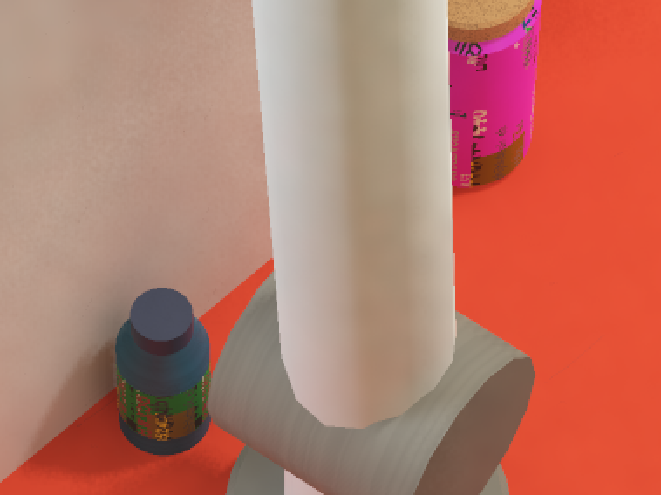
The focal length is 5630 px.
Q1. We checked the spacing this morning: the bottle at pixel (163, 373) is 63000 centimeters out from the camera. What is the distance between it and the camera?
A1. That 63000 centimeters doesn't fit this picture. I'd estimate 268 centimeters.

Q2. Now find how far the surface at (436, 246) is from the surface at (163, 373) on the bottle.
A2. 28 centimeters

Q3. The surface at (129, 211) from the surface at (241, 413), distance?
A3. 13 centimeters

